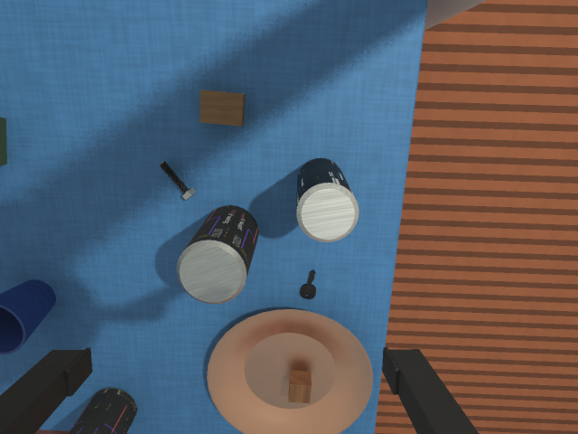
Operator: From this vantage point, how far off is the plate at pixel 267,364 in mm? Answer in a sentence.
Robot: It's about 532 millimeters away.
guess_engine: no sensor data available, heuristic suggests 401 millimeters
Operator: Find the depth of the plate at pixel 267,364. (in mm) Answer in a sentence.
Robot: The plate at pixel 267,364 sits about 532 millimeters away.
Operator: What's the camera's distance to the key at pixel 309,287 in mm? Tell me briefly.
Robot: Maybe 496 millimeters.
